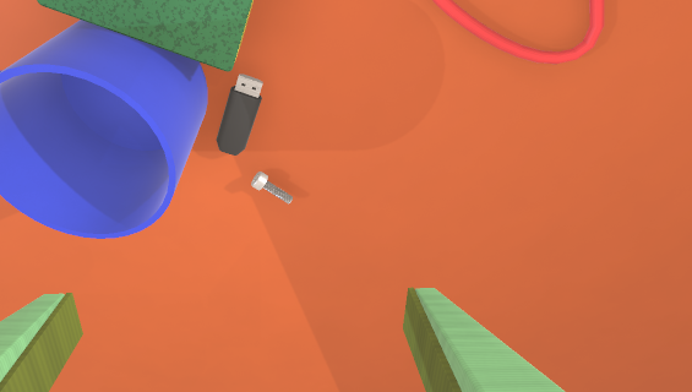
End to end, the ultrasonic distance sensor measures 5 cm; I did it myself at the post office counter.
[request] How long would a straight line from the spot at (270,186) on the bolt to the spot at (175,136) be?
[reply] around 10.4 cm
